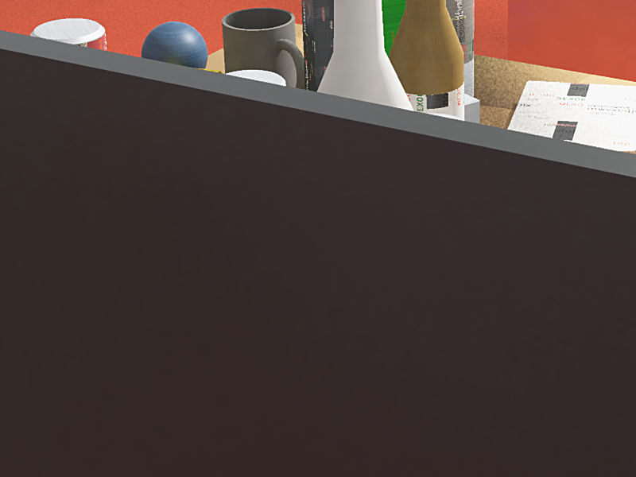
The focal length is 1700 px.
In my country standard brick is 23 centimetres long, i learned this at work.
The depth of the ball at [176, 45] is 166.9 centimetres.
